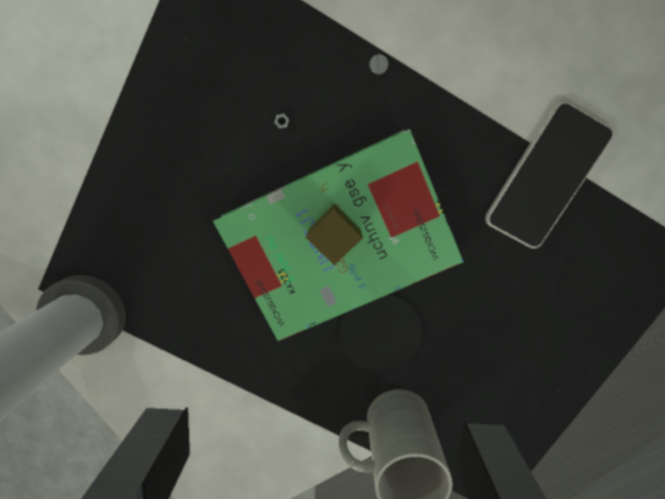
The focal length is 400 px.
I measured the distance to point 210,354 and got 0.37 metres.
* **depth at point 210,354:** 0.37 metres
